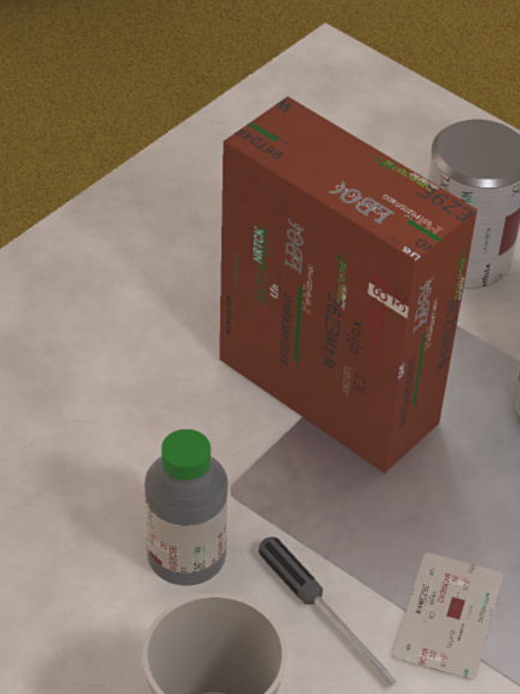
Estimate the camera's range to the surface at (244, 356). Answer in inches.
46 inches
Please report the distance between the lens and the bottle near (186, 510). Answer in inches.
40 inches
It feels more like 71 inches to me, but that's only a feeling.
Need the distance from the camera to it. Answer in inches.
40 inches
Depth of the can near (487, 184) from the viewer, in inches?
46 inches
